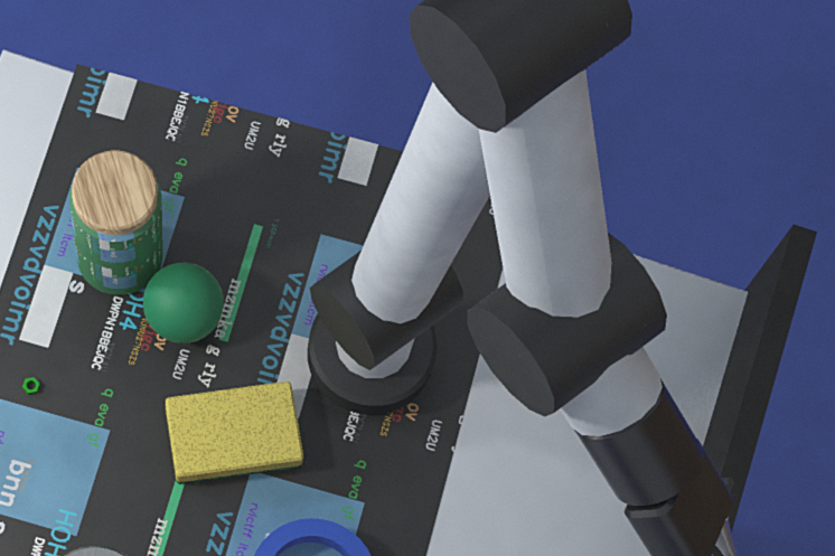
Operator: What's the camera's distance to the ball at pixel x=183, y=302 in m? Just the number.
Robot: 1.76
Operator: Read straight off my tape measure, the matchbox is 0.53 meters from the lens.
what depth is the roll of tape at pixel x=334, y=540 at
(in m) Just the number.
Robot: 1.74
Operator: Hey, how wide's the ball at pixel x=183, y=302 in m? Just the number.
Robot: 0.07
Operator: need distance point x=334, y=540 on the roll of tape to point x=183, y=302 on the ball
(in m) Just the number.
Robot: 0.24
